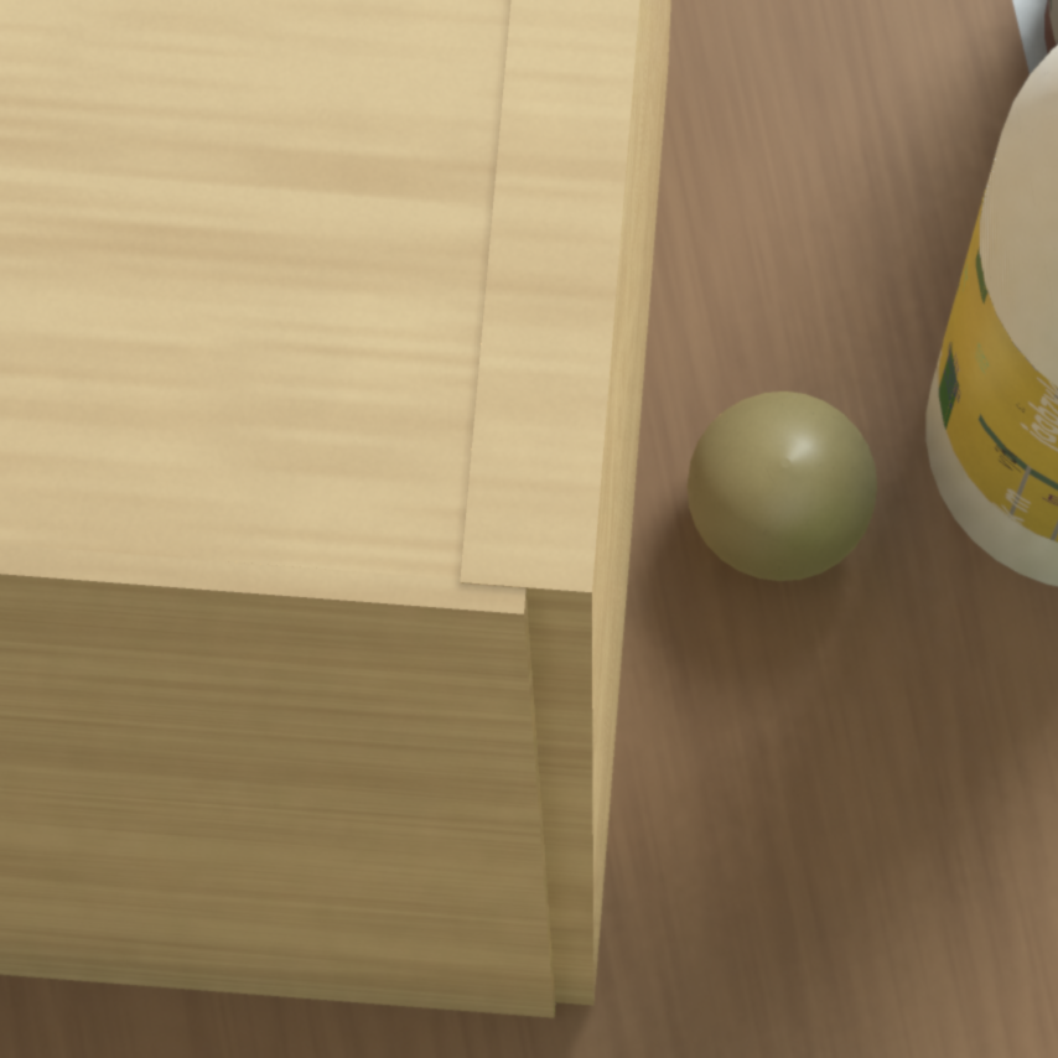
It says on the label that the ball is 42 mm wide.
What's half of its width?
That comes to 21 mm.
